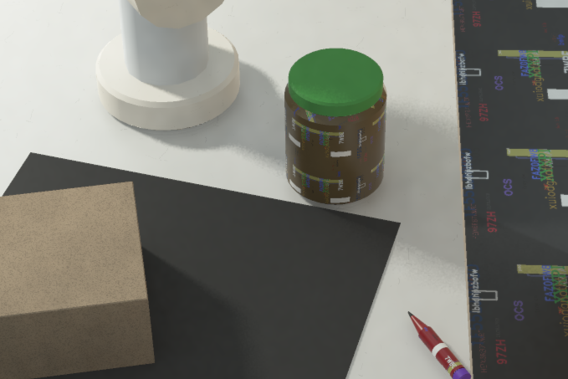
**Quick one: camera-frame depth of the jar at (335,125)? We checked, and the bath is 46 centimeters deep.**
129.1 centimeters

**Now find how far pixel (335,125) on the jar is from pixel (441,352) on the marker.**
21.9 centimeters

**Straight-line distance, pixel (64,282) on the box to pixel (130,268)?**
5.3 centimeters

